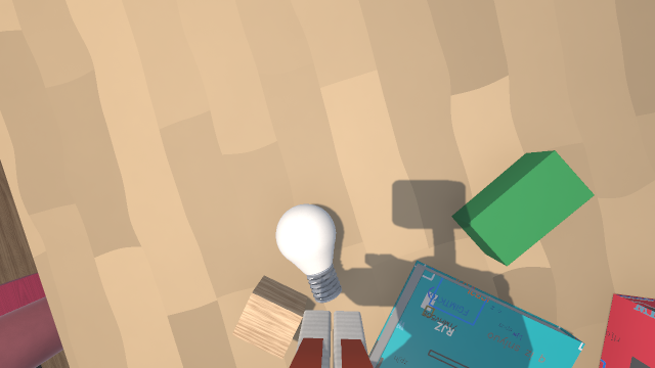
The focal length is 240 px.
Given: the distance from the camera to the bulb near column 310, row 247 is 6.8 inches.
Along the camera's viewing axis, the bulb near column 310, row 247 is 6.8 inches out.
